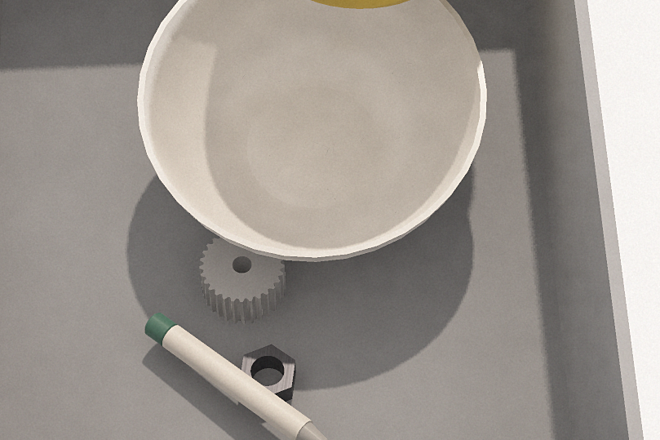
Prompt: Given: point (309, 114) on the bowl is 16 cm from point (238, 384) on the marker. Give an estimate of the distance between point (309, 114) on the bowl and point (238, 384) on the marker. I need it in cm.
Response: 16 cm

